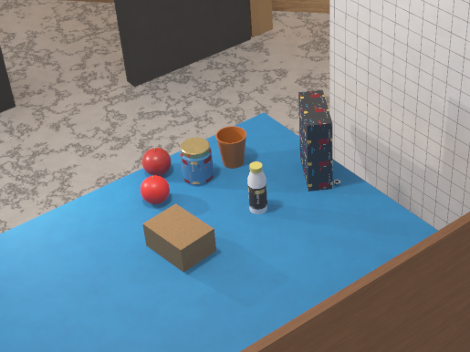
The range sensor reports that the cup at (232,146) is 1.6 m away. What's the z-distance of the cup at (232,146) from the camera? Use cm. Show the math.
Distance = 160.0 cm (given)
No estimate is needed, so the answer is 160.0 cm.
